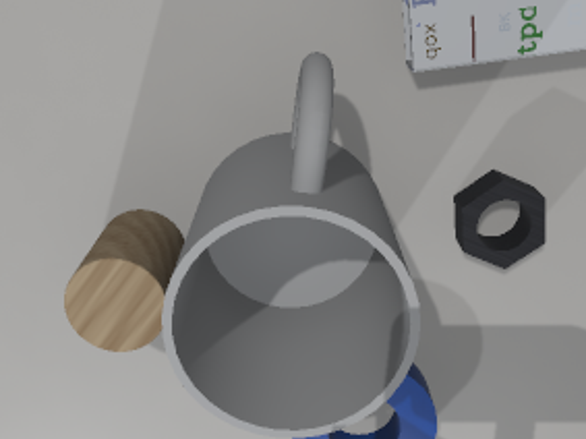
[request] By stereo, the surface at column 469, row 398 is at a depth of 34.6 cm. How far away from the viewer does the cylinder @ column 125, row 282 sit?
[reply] The camera is 26.7 cm from the cylinder @ column 125, row 282.
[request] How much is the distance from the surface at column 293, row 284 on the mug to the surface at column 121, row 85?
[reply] 10.6 cm
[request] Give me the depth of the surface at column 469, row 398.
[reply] It's 34.6 cm, as stated.
